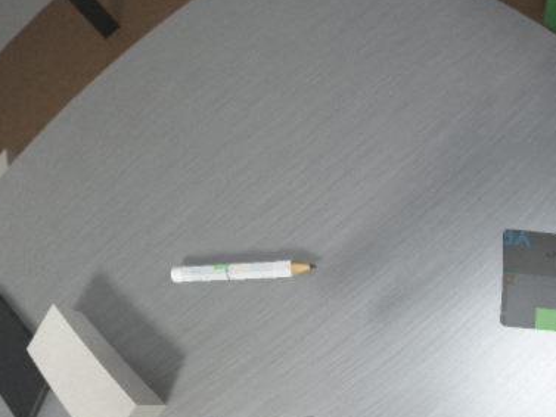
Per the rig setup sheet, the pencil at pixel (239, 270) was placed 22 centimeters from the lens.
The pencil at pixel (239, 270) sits 22 centimeters from the camera.
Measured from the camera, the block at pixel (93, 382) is 19.4 centimeters away.
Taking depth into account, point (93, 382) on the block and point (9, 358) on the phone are 13.2 centimeters apart.
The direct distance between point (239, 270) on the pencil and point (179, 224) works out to 6.6 centimeters.
